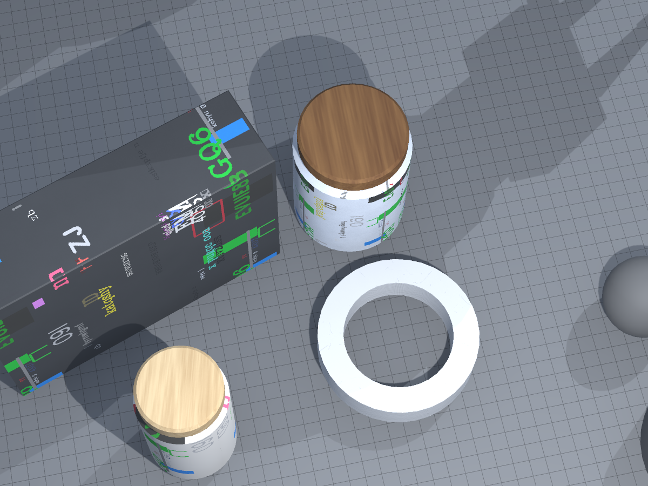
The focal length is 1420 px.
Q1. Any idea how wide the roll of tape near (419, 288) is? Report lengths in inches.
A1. 4.4 in

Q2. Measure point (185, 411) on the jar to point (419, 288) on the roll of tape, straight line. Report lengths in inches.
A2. 8.4 in

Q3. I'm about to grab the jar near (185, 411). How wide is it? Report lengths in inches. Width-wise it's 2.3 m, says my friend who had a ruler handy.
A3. That 2.3 m doesn't fit this picture. I'd estimate 2.3 in.

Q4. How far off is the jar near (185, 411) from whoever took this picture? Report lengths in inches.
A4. 33.9 in

